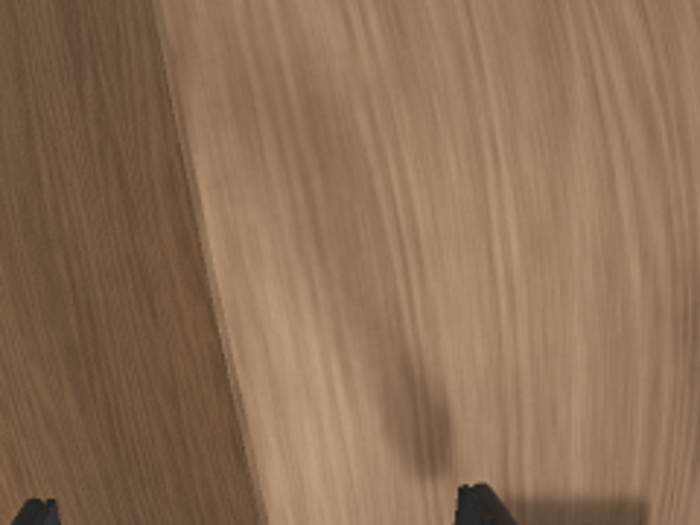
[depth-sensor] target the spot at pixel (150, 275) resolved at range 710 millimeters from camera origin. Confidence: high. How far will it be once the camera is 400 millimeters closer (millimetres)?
310 millimeters
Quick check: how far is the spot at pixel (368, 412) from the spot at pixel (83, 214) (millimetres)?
~683 millimeters
